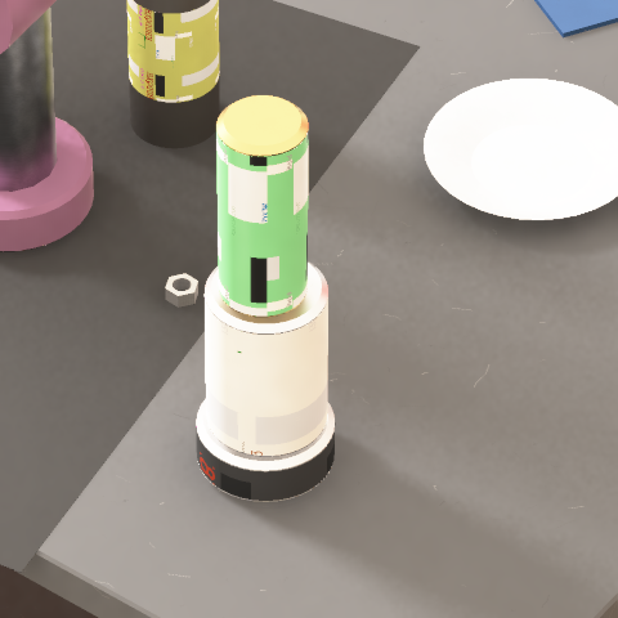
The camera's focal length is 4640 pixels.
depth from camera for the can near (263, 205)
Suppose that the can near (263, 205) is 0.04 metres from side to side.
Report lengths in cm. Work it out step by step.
Actual span = 4.0 cm, as given
Opposite edges: (218, 206), (307, 206)
Span in pixels = 307 - 218 = 89 px
Depth = focal length · actual span / span in pixels = 4640 · 4.0 / 89 = 208.5 cm
